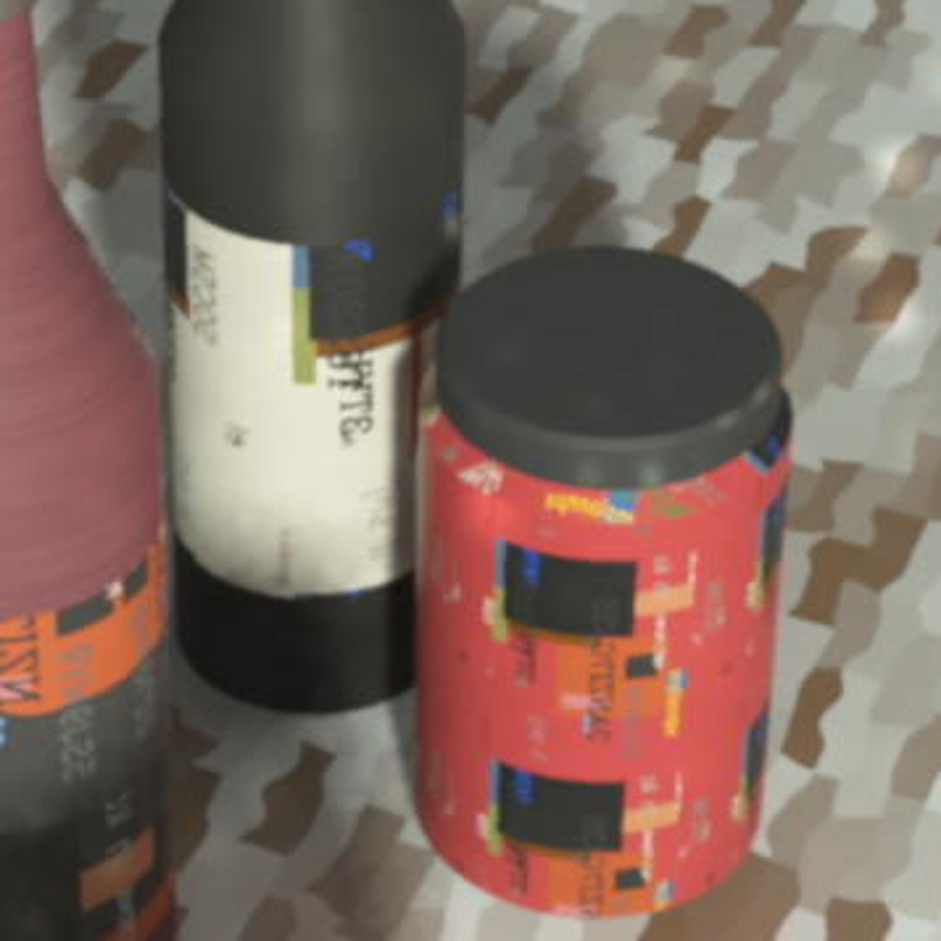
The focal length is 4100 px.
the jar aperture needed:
87 mm
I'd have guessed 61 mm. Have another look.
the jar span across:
87 mm
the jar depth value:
951 mm
